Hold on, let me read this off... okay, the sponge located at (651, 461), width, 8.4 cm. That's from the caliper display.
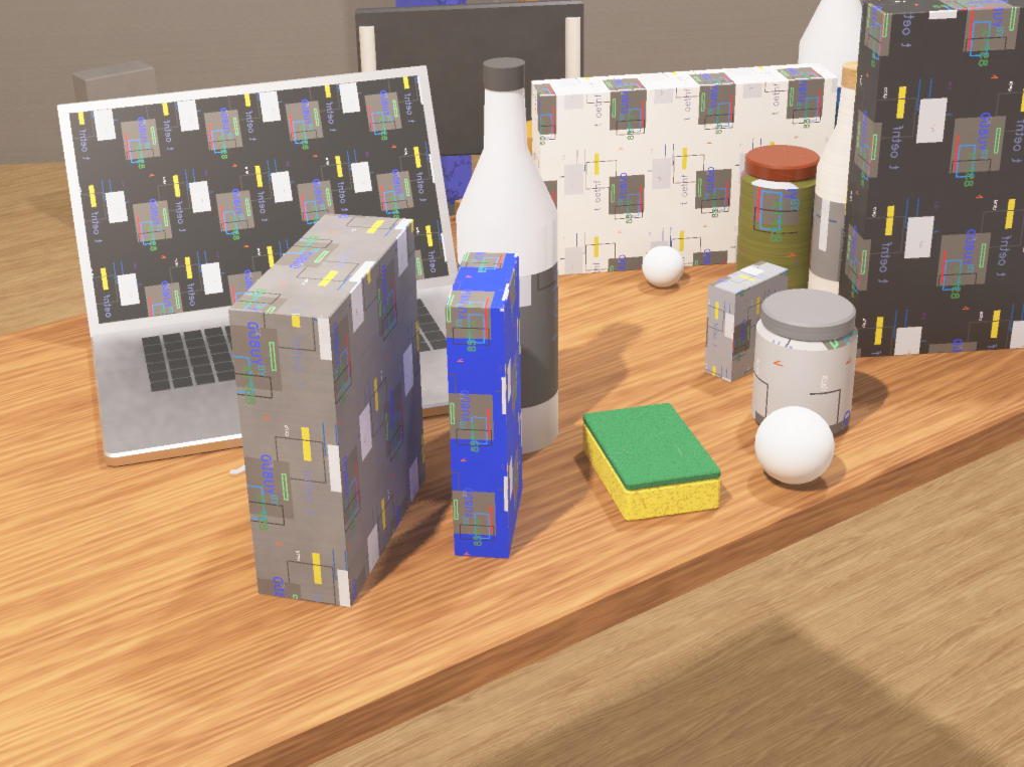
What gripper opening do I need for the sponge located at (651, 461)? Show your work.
Physical size = 8.4 cm (from the question)
No estimate is needed, so the answer is 8.4 cm.
